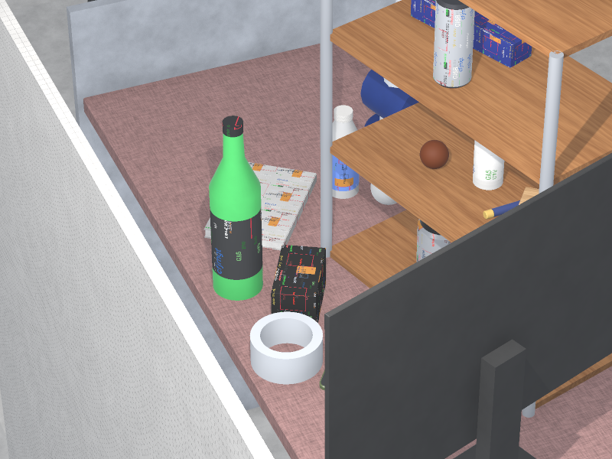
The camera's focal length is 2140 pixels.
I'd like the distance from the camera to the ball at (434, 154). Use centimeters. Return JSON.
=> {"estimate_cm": 310}
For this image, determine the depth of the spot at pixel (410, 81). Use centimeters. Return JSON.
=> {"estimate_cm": 296}
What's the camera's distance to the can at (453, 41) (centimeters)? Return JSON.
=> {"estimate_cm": 290}
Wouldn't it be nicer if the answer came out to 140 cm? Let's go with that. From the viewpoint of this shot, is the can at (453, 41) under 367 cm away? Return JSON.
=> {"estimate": true}
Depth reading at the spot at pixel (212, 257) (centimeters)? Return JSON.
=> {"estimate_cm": 321}
